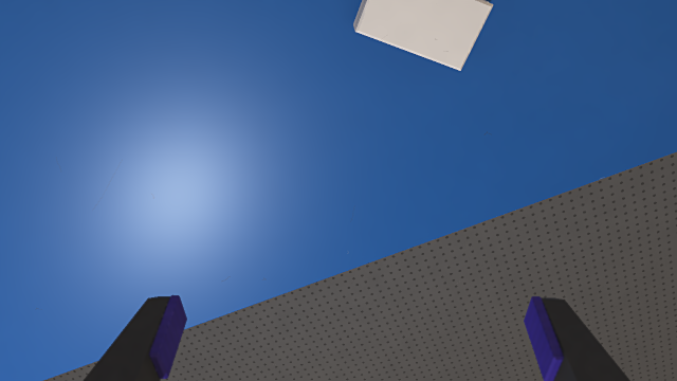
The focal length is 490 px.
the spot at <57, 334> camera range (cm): 40.5
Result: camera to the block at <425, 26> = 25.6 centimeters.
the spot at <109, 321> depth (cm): 37.5
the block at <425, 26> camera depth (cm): 25.6
